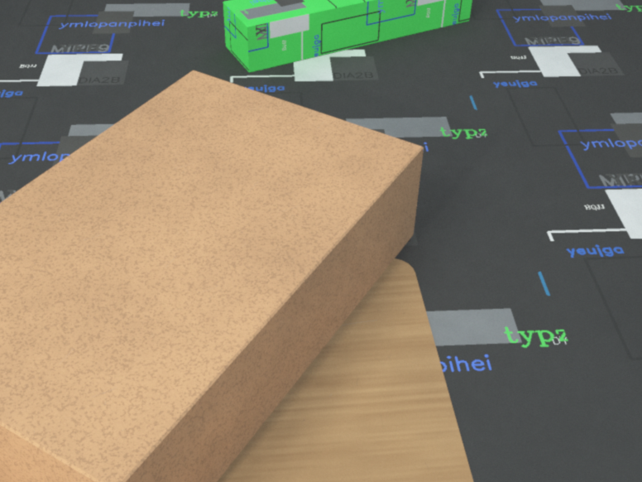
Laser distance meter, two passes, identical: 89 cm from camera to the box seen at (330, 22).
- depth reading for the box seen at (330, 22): 89 cm
